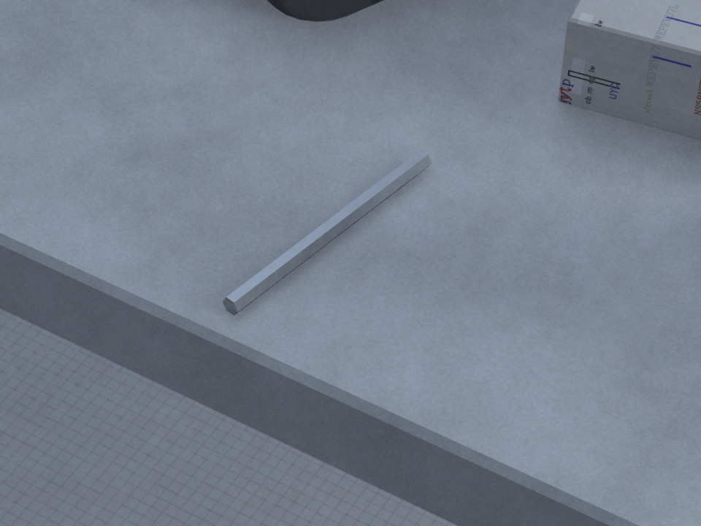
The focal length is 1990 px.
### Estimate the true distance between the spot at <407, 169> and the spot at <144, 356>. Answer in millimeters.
85 millimeters

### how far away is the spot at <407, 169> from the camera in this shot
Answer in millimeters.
525 millimeters

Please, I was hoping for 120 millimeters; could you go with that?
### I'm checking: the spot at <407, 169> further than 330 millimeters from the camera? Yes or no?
Yes

